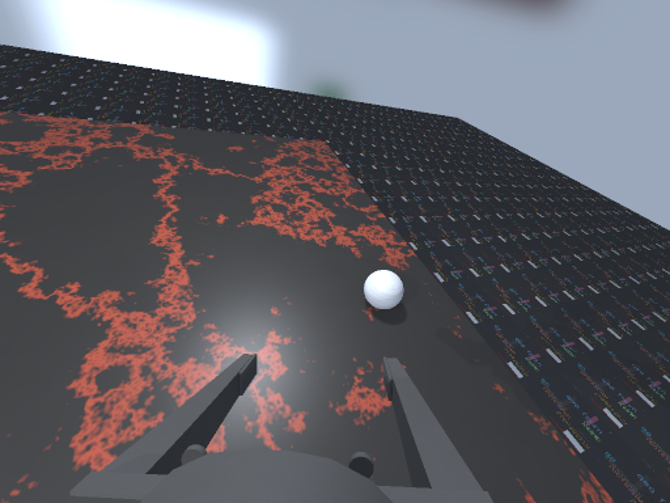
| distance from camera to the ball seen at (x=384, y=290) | 44.4 cm |
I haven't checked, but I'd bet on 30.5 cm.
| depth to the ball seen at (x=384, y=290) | 44.4 cm |
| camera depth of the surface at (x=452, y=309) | 52.4 cm |
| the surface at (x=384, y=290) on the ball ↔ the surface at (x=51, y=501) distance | 41.1 cm |
